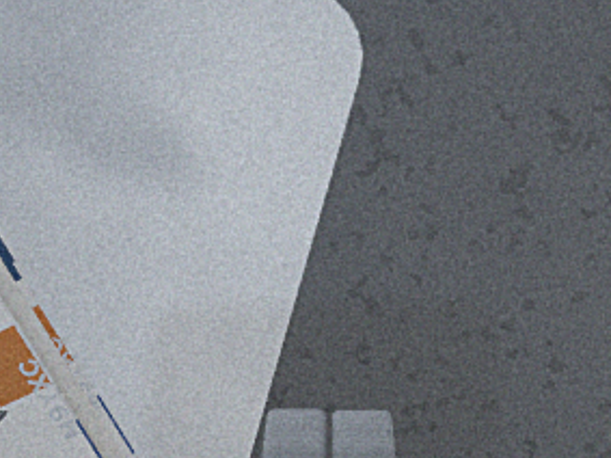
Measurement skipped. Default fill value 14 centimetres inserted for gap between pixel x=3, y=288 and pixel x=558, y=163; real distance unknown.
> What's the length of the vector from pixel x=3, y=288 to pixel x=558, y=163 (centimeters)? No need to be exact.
11 centimetres
